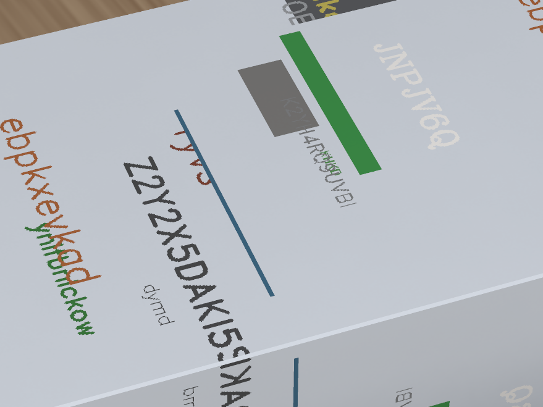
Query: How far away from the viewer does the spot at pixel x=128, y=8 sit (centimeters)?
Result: Along the camera's viewing axis, the spot at pixel x=128, y=8 is 86.1cm out.
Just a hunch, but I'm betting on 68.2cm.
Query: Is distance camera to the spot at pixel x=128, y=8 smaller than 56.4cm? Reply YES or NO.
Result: NO
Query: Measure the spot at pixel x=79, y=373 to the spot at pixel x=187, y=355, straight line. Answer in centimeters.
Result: A string stretched from the spot at pixel x=79, y=373 to the spot at pixel x=187, y=355 would measure 3cm.
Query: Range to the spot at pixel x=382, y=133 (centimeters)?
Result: The spot at pixel x=382, y=133 is at a depth of 72.4cm.
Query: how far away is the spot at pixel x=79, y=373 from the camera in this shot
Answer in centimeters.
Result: The camera sees the spot at pixel x=79, y=373 at a depth of 65.5cm.
